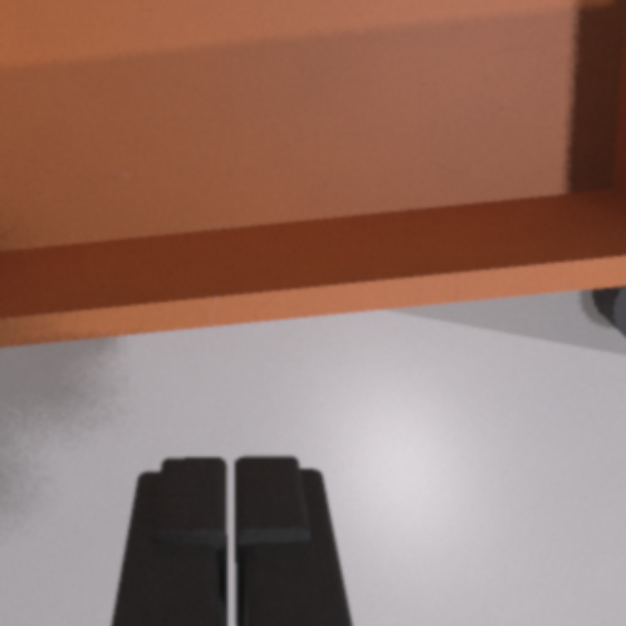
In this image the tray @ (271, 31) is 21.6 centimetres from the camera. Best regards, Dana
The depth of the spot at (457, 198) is 24.2 centimetres.
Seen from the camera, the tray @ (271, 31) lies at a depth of 21.6 centimetres.
